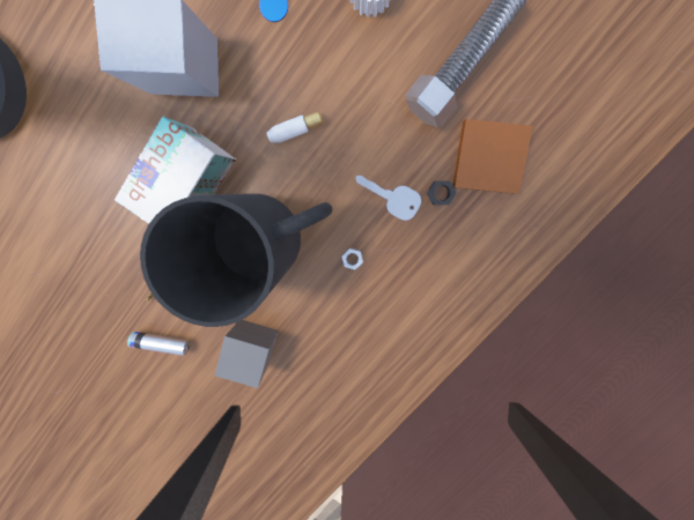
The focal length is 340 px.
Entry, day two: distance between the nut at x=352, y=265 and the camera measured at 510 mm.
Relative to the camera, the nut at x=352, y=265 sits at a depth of 510 mm.
